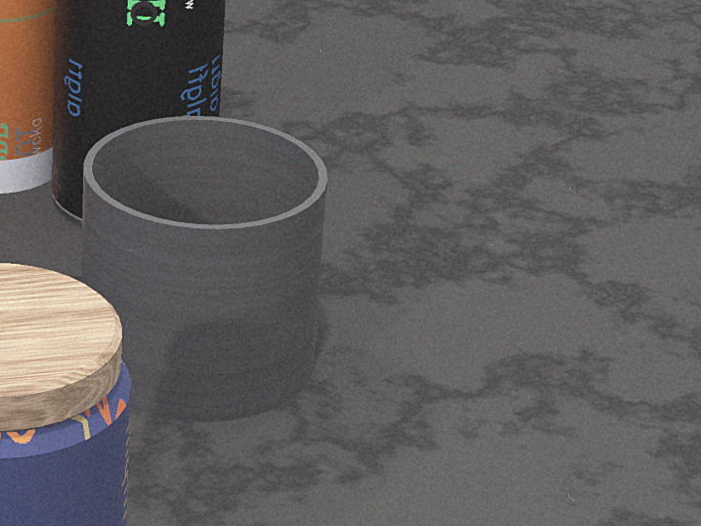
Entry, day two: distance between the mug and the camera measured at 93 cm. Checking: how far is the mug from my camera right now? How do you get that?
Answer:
Depth ≈ 93.0 cm (your figure)
So the depth is 93.0 cm.
